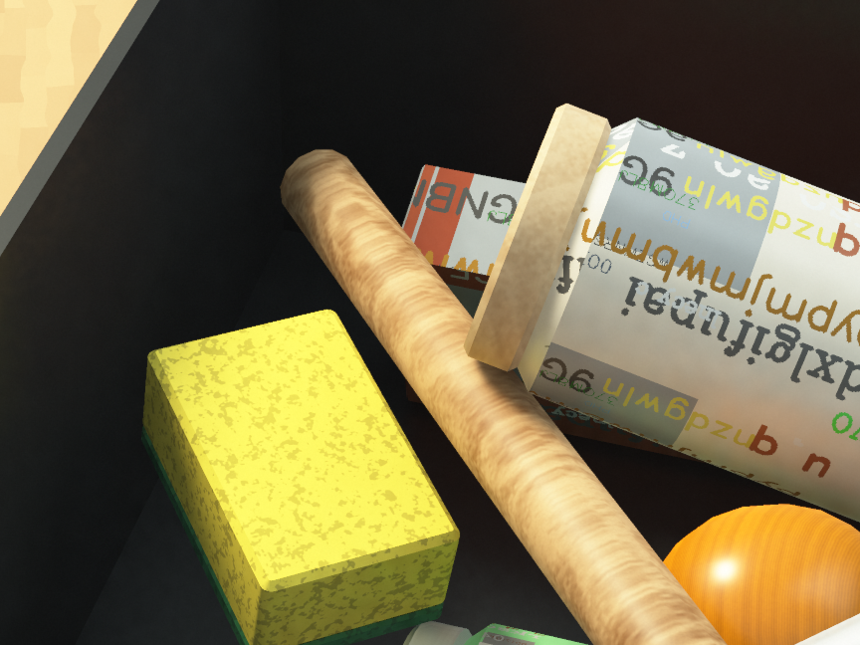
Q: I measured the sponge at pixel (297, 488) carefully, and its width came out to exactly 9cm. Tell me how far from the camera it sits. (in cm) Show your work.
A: True size ≈ 9.0 cm (your figure)
Edge pixels: (187, 536), (403, 432)
Size in pixels = √((403 - 187)² + (536 - 432)²) = 240 px
Focal length ≈ 2460 px
Depth = focal length · true size / size in pixels = 2460 · 9.0 / 240 = 92.2 cm
